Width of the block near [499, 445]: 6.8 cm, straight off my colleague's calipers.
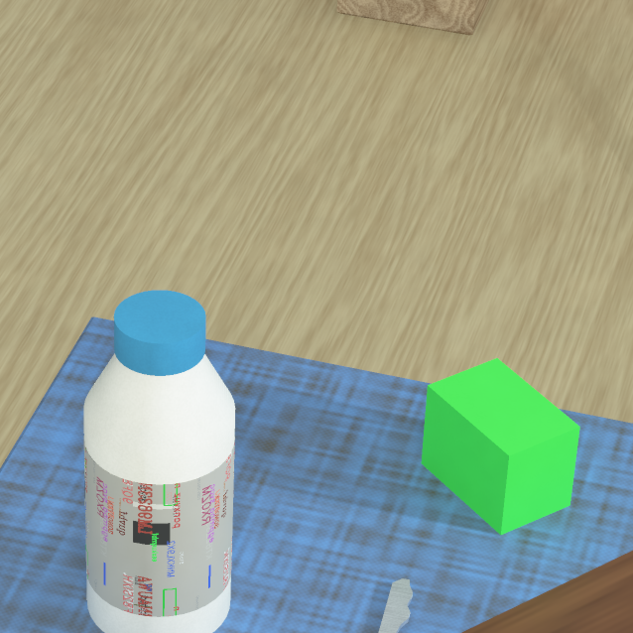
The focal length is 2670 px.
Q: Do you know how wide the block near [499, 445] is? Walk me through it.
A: Physical span = 6.8 cm (from the question)
There's nothing to calculate: the width is 6.8 cm.
